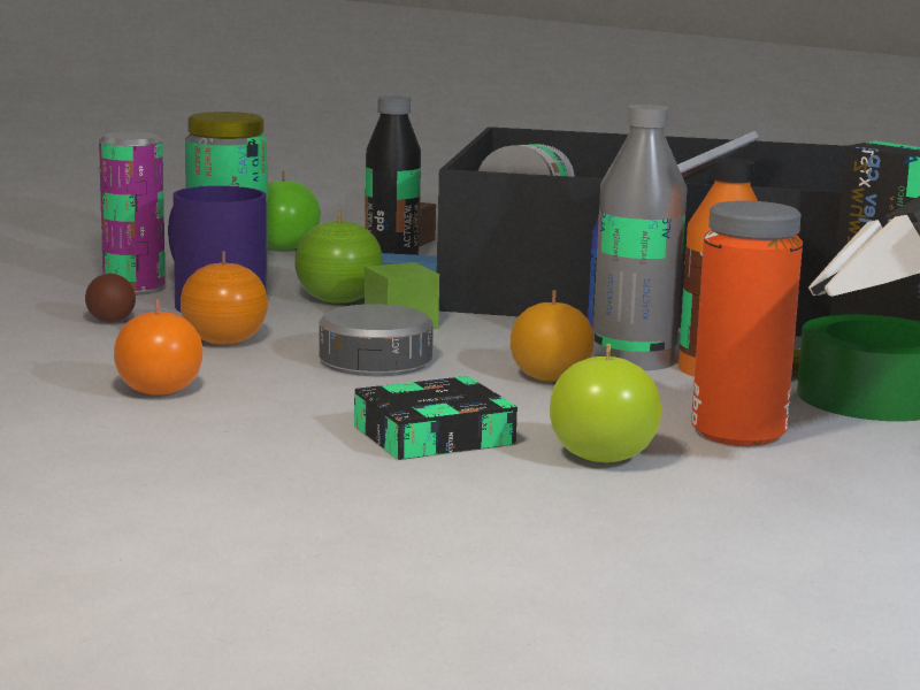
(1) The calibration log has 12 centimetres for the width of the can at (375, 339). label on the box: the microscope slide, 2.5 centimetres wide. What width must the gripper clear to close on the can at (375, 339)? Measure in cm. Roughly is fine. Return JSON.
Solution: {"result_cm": 12}
